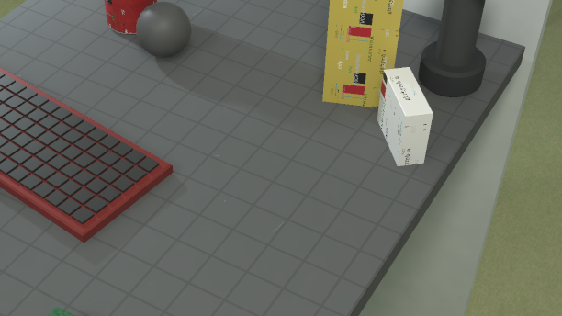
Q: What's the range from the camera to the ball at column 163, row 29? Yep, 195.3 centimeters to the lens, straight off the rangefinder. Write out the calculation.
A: Depth = 195.3 cm (from the question)
So the depth is 195.3 cm.
